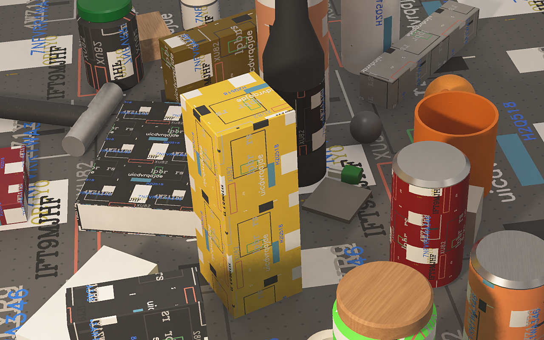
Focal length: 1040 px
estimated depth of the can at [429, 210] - 87.4 centimeters
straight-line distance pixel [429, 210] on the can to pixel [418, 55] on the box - 35.6 centimeters
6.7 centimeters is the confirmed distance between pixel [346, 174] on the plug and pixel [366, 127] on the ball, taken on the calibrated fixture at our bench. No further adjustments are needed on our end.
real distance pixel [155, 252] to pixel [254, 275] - 13.5 centimeters
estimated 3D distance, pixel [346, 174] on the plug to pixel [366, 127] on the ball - 6.7 centimeters
